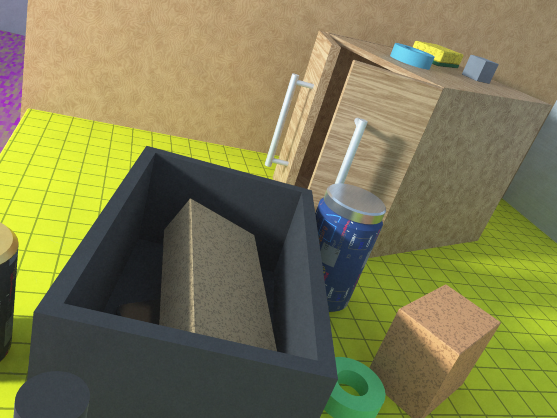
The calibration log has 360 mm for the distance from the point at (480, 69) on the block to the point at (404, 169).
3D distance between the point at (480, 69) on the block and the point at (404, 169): 360 mm
